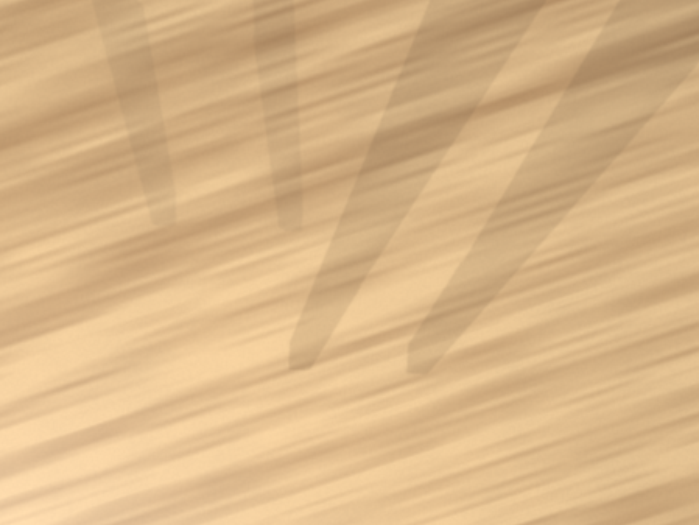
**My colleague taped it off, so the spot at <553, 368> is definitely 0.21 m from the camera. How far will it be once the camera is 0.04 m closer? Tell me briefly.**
It works out to 0.17 m.

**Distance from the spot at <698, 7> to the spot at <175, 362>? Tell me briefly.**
0.201 m

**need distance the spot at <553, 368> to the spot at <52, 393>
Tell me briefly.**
Straight line: 0.162 m.

